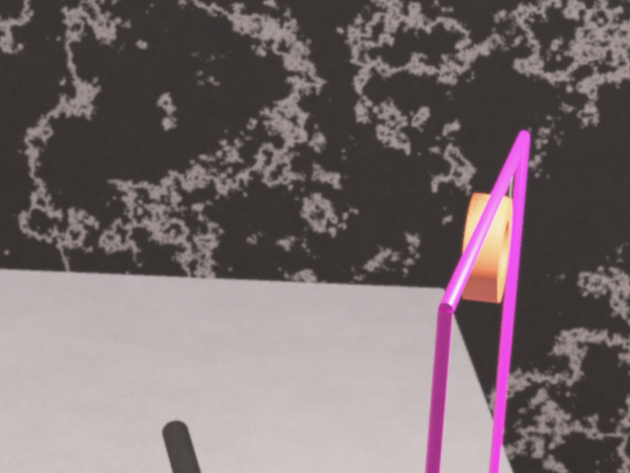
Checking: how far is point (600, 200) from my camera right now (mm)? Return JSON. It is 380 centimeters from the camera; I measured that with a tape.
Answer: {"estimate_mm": 3800}
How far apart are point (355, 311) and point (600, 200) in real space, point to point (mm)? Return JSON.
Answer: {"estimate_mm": 1552}
